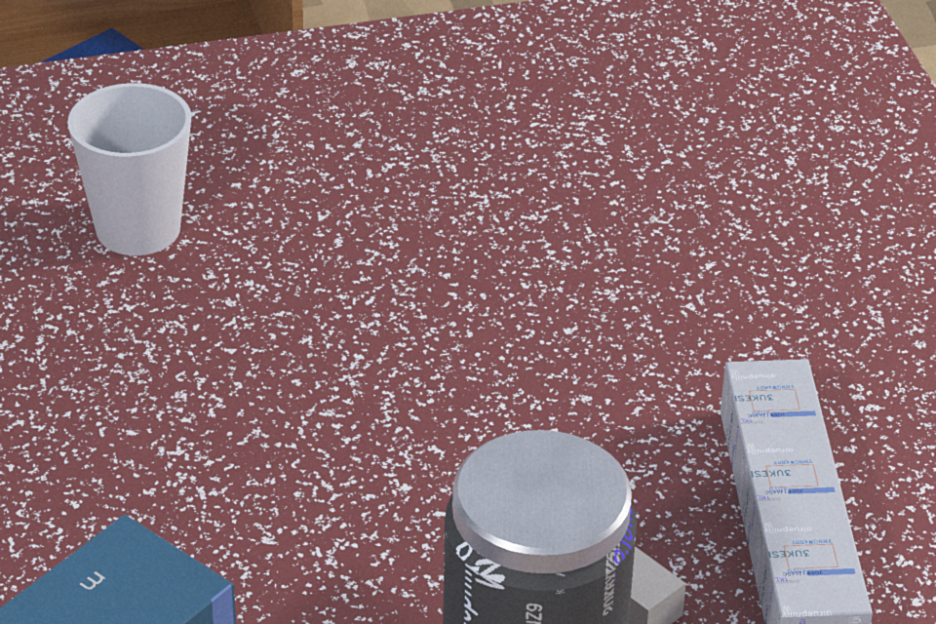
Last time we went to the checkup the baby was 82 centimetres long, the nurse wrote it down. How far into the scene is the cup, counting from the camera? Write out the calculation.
True size ≈ 9.6 cm
Endpoints: (129, 83), (129, 254)
Apparent size = 254 - 83 = 171 px
Focal length ≈ 2720 px
Depth = focal length · true size / apparent size = 2720 · 9.6 / 171 = 152.7 cm
